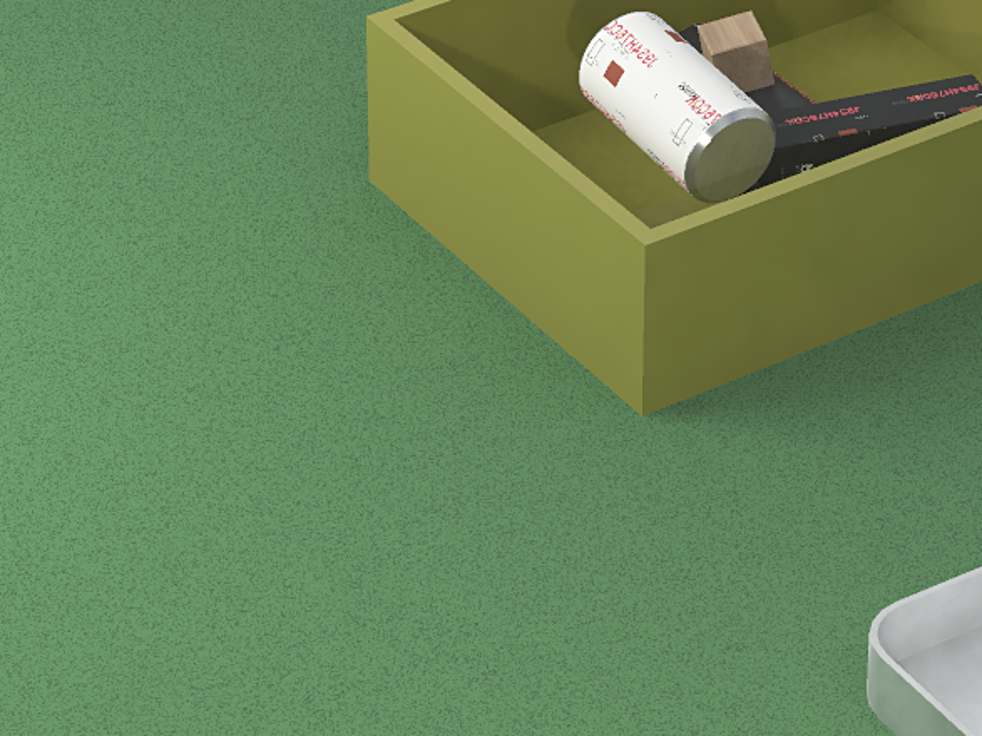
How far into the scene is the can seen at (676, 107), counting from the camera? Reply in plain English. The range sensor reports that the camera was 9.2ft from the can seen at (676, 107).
In camera coordinates, the can seen at (676, 107) has a depth of 9.2ft.
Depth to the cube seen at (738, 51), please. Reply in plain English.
The depth of the cube seen at (738, 51) is 9.7ft.
